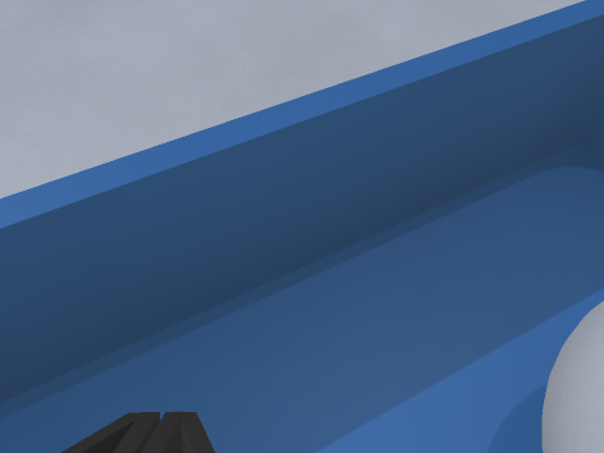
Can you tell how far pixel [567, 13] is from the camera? 10.8 cm.
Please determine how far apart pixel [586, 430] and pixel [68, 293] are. 8 cm.
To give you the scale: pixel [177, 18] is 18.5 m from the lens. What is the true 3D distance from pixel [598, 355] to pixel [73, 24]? 17.3 cm.
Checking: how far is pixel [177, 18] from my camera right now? Roughly 18.5 cm. The 18.5 m figure must have the wrong number or unit.
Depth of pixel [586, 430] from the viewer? 7.2 cm.
